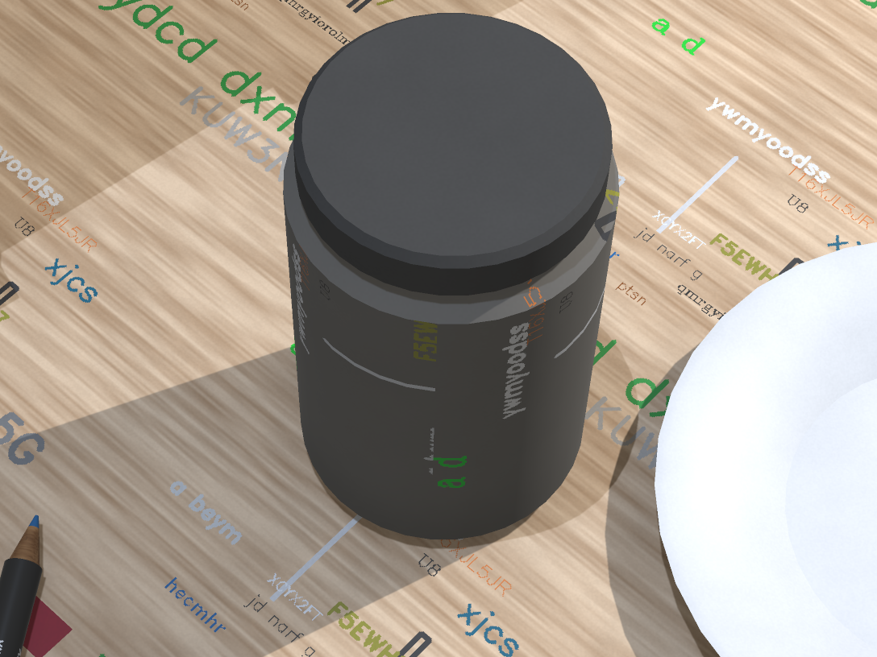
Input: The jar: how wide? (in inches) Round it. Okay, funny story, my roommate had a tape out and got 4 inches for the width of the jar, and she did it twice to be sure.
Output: 4 inches
